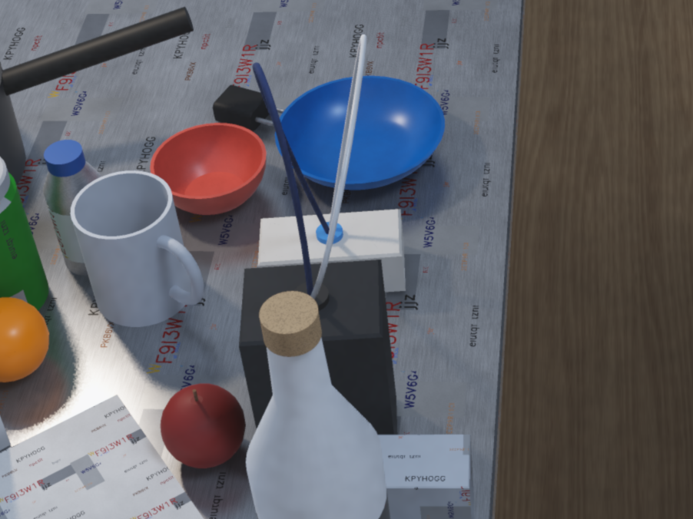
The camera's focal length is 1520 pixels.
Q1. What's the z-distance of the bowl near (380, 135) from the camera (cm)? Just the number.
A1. 133

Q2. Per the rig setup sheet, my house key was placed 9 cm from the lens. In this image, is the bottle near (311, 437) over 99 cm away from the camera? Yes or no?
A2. no

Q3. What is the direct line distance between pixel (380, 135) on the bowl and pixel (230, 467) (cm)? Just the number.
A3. 37

